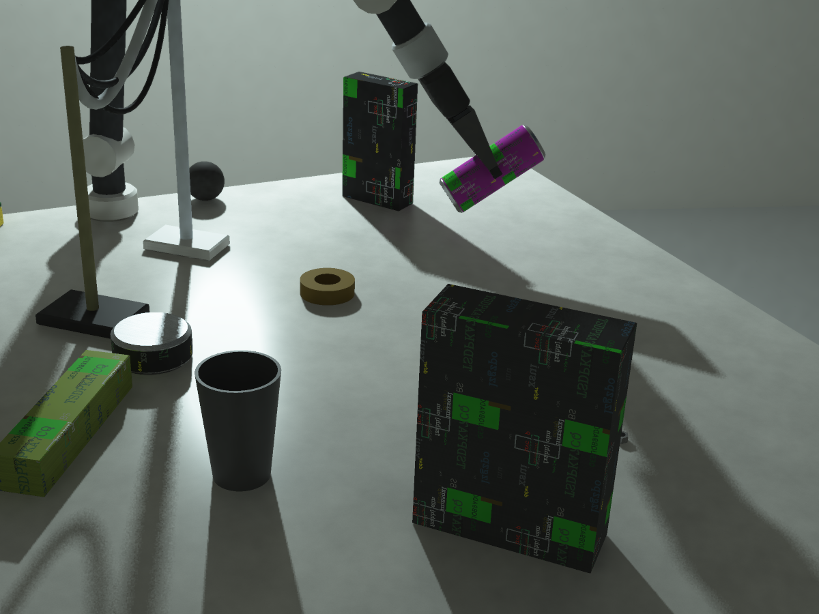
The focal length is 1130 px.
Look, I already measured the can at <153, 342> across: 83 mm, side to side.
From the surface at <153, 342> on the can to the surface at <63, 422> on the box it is 173 mm.
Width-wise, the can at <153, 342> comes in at 83 mm.
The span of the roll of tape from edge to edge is 66 mm.
